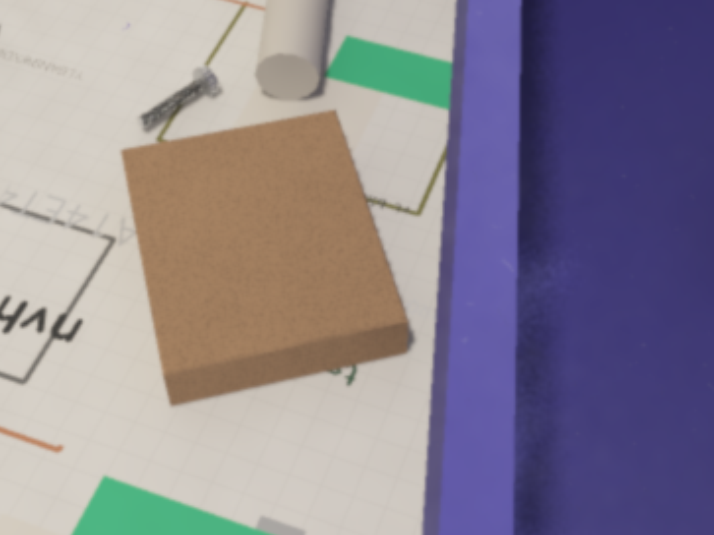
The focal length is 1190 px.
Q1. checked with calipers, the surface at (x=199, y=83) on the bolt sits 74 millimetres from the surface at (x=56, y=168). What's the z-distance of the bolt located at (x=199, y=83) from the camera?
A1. 537 millimetres.

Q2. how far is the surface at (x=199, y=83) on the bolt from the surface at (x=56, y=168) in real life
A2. 74 millimetres.

